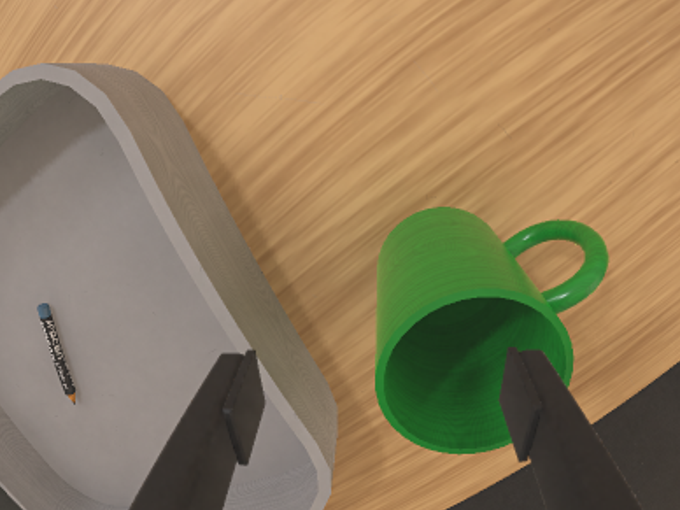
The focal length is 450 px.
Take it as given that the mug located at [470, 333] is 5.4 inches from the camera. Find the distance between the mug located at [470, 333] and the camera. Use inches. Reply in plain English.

The stated value is 5.4 inches.

